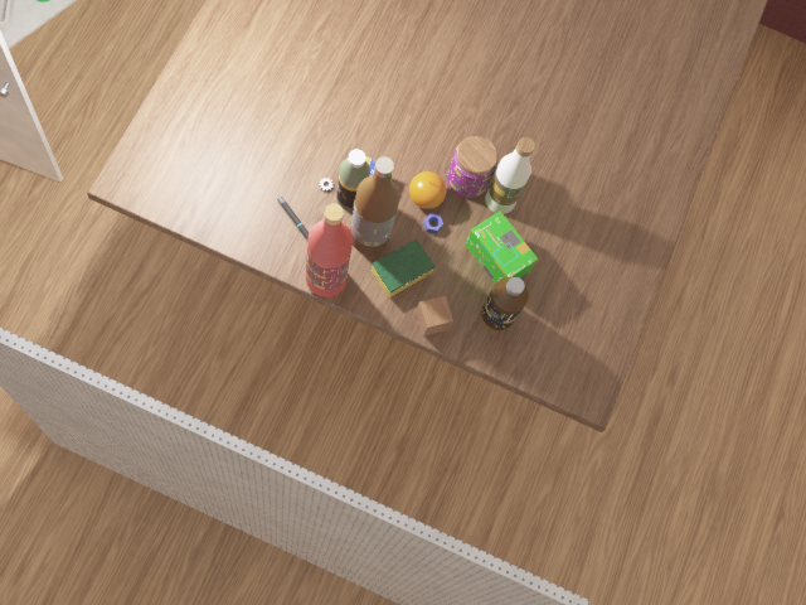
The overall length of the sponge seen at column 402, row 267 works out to 0.1 m.
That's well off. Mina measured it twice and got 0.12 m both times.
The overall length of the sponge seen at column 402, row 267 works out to 0.12 m.
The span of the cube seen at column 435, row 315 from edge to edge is 0.07 m.
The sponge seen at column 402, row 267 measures 0.08 m across.
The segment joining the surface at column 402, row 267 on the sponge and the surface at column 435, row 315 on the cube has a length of 0.13 m.
